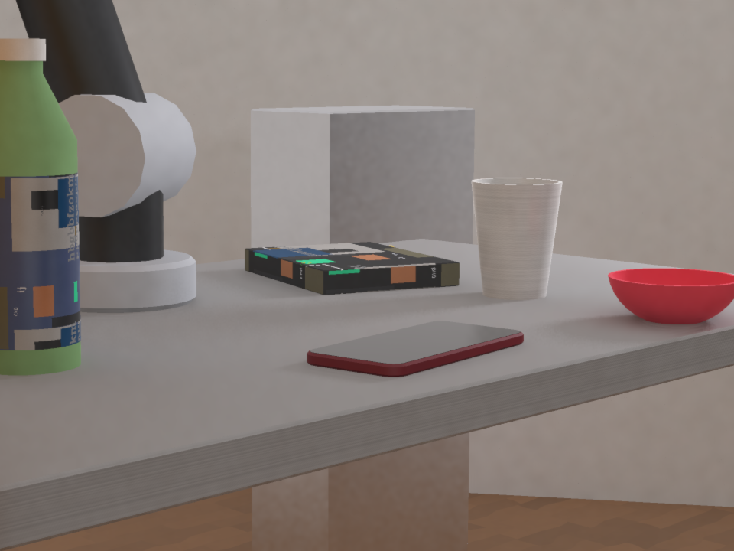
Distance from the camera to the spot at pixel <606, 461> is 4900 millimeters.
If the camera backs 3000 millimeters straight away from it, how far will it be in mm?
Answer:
7900 millimeters
